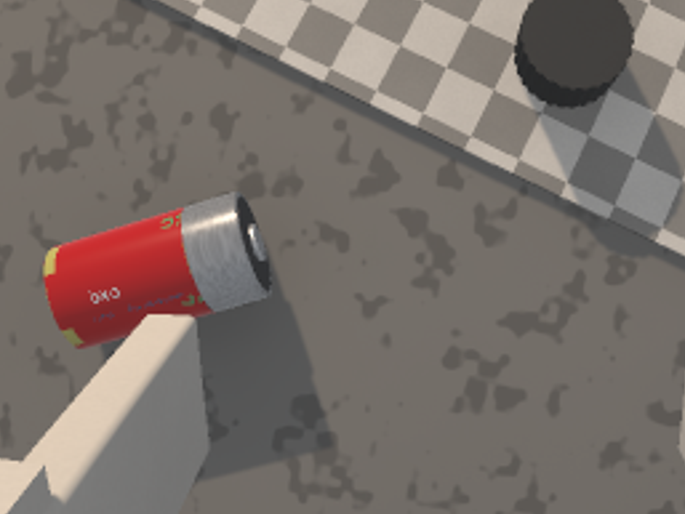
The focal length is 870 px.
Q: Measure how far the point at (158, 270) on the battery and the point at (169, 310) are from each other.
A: approximately 10 mm
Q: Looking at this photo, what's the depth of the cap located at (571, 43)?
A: approximately 192 mm
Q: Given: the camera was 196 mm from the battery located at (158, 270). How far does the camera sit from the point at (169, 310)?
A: approximately 200 mm
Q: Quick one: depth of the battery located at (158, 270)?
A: 196 mm
